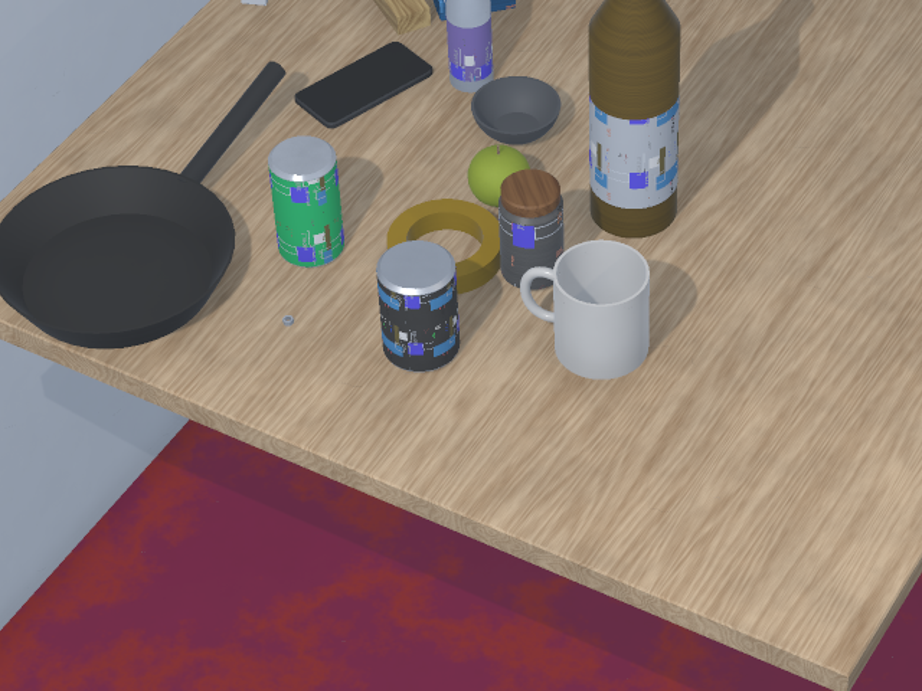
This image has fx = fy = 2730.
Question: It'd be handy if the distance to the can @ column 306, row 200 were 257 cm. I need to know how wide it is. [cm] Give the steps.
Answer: Depth: about 265.0 cm
Edge pixels: (273, 204), (339, 198)
Size in pixels = sqrt((339 - 273)^2 + (204 - 198)^2) = 66 px
Real size = depth * size in pixels / focal length = 265.0 * 66 / 2730 = 6.4 cm
